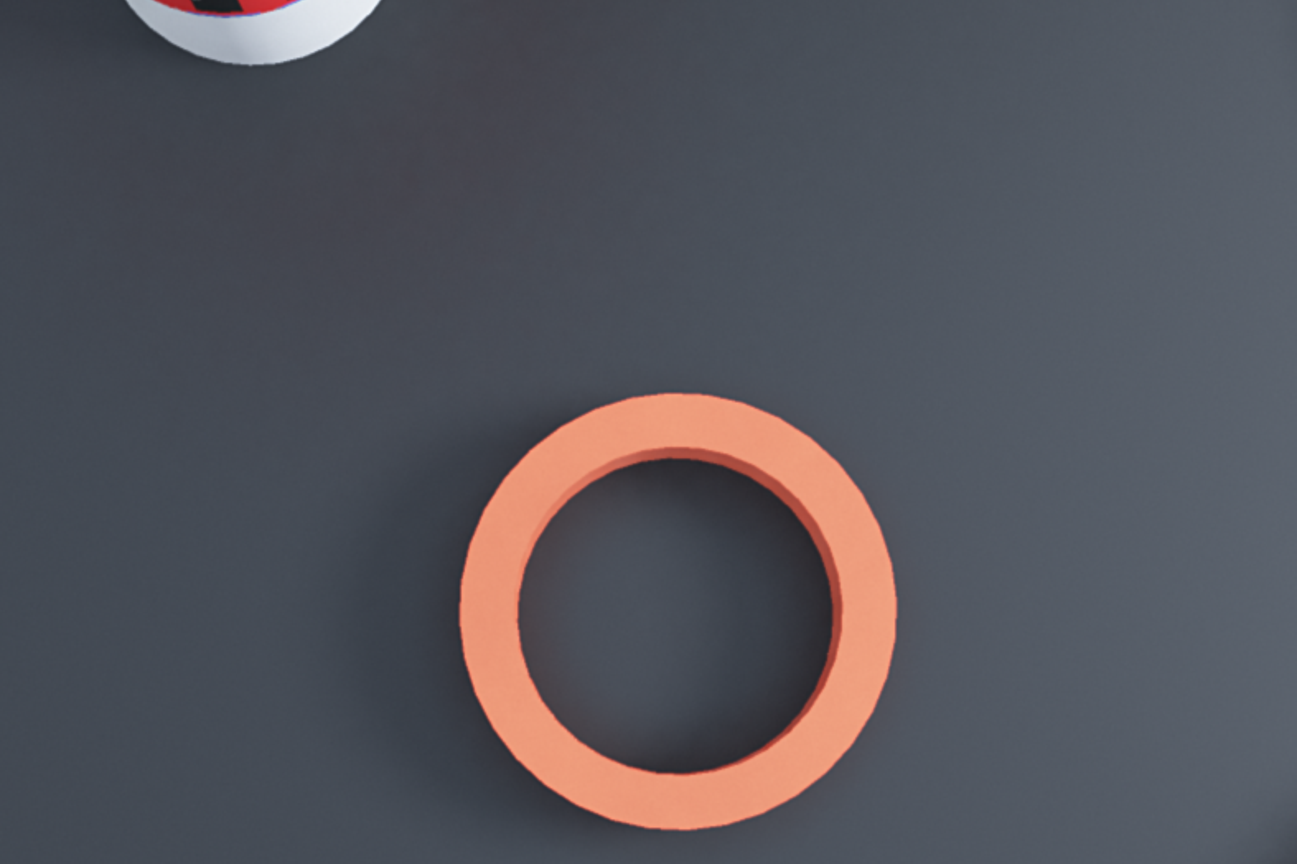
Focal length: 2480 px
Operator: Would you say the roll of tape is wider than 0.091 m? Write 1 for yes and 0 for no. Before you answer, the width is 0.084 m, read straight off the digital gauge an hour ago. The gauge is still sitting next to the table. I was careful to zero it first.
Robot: 0.
